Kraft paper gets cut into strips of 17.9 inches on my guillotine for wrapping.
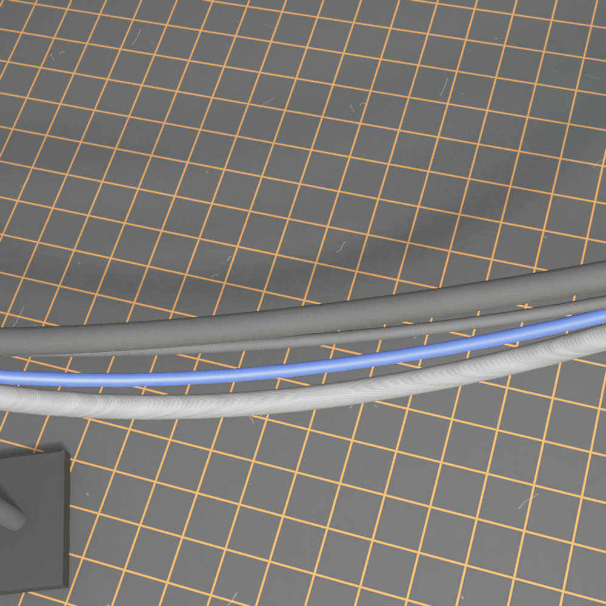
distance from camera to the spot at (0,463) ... 25.1 inches
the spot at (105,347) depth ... 15.3 inches
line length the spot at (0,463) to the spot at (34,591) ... 3.1 inches
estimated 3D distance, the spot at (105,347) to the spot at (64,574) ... 10.5 inches
